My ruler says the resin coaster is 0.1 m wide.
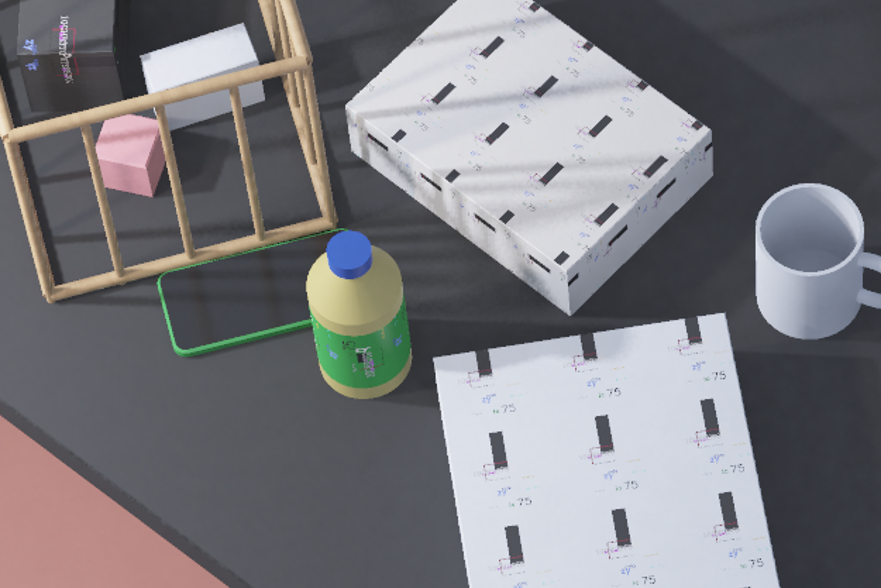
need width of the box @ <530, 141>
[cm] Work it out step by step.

Depth ~ 334.3 cm
Endpoints: (407, 46), (653, 233)
Size in the image = sqrt((653 - 407)**2 + (233 - 46)**2) = 309 px
Focal length ~ 4770 px
Physical size = depth * size in the image / focal length = 334.3 * 309 / 4770 = 21.7 cm
